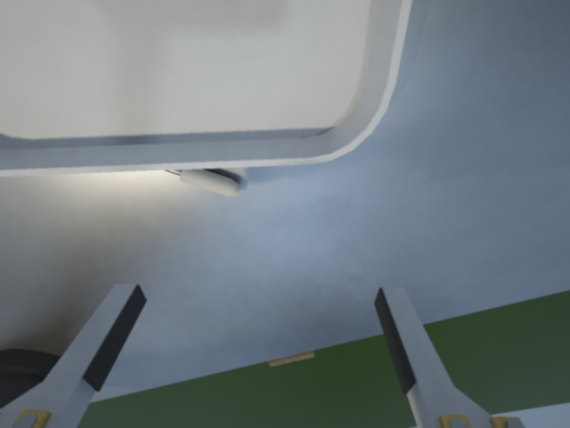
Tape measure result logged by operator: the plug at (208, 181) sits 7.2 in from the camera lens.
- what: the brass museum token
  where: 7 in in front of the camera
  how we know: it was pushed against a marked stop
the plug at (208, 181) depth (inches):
7.2
